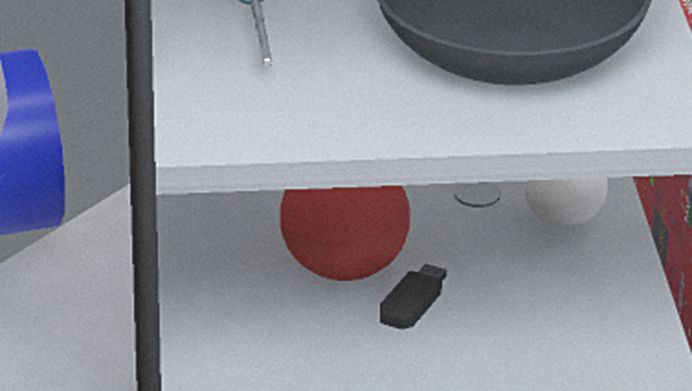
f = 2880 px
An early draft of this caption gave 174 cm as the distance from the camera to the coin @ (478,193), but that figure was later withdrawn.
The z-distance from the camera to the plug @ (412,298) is 140 cm.
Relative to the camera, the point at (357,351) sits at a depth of 138 cm.
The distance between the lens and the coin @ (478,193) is 150 cm.
